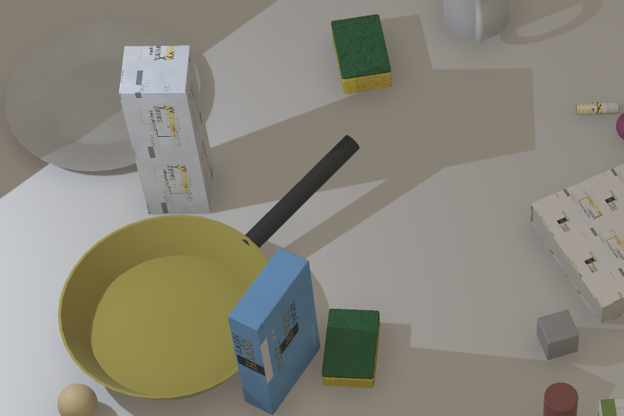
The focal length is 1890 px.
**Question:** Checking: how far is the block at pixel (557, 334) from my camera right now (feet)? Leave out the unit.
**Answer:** 6.7

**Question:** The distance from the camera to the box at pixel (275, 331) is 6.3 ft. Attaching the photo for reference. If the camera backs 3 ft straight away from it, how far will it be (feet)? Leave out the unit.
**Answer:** 9.3

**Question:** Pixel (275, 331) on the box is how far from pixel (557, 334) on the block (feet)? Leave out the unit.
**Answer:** 1

